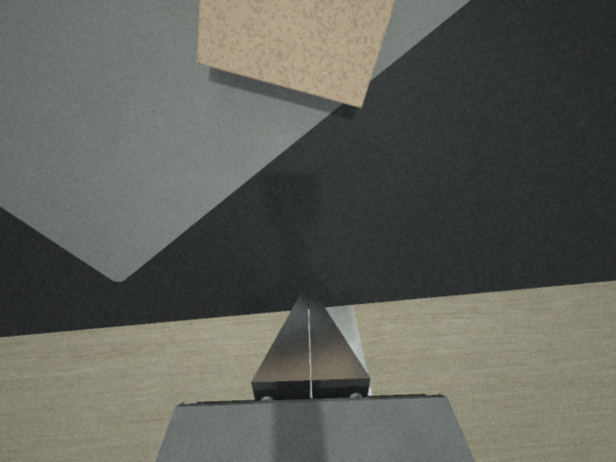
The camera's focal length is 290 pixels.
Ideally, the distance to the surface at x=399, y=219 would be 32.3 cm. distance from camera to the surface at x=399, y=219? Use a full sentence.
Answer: The camera is separated from the surface at x=399, y=219 by 27.5 cm.
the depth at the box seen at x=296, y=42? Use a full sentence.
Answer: Measured from the camera, the box seen at x=296, y=42 is 16.8 cm away.
